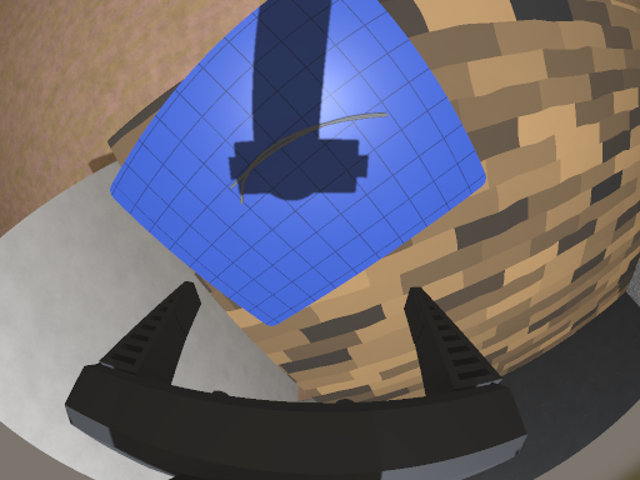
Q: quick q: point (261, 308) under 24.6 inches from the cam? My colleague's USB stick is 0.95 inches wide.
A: Yes.
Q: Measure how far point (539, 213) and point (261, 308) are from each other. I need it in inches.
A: 23 inches.
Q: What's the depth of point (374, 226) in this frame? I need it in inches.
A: 16 inches.
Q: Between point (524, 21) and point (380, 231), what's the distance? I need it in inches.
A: 17.2 inches.
